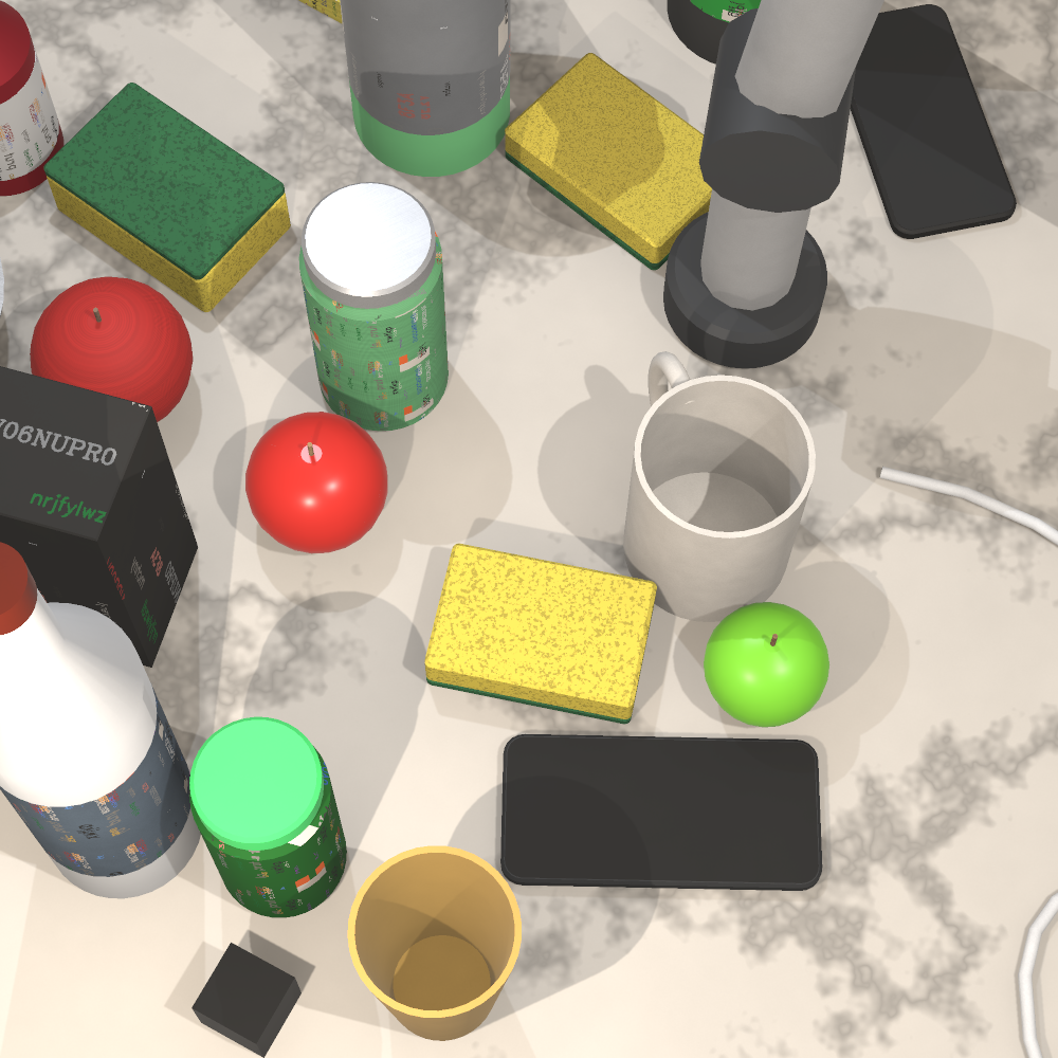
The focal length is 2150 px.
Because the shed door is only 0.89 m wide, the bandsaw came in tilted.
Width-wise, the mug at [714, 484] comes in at 0.081 m.
